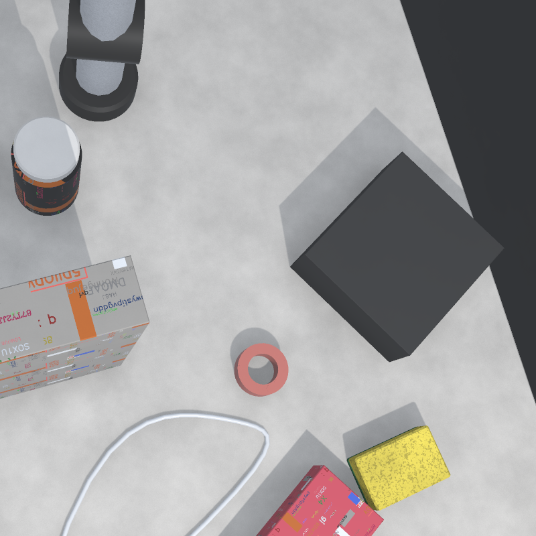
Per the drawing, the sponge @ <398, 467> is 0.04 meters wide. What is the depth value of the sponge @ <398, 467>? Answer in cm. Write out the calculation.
True size = 4.0 cm (your figure)
Opposite edges: (386, 441), (411, 495)
Size in pixels = sqrt((411 - 386)^2 + (495 - 441)^2) = 60 px
Focal length: about 940 px
Depth = focal length * true size / size in pixels = 940 * 4.0 / 60 = 62.7 cm
